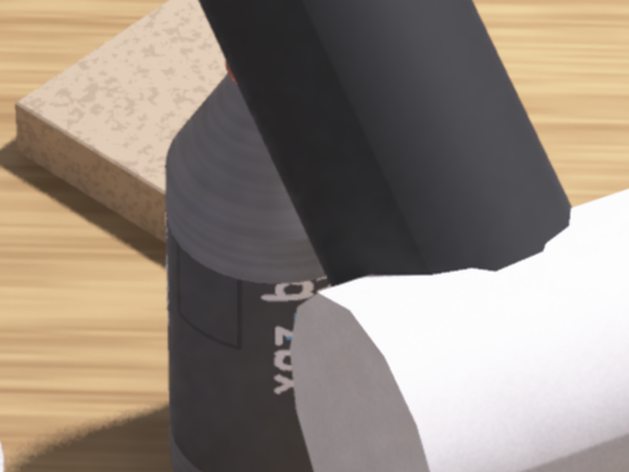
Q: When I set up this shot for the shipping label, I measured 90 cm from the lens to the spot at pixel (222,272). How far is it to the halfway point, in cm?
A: 45 cm.
